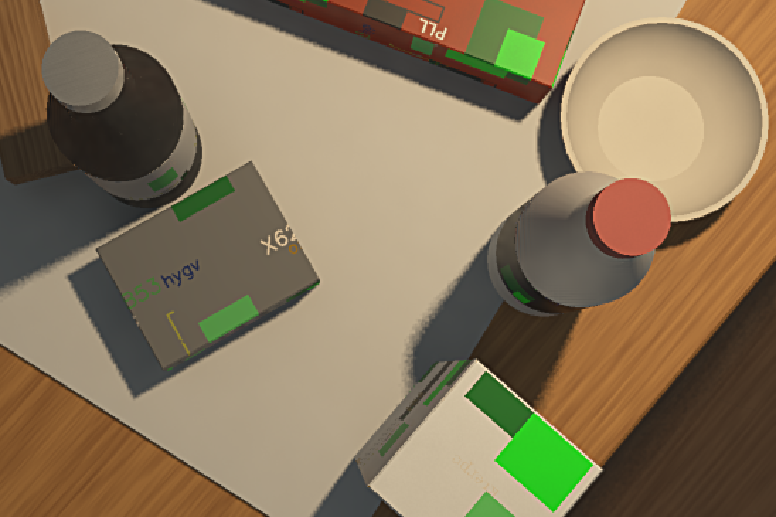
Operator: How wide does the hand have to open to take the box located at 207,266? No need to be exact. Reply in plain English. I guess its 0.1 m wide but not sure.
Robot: Around 0.09 m across.
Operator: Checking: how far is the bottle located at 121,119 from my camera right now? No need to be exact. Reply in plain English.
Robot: The bottle located at 121,119 sits about 0.63 m away.
